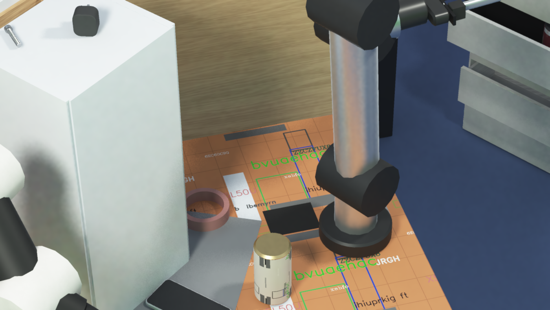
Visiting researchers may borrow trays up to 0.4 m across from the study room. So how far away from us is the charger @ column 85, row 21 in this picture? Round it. 2.3 m
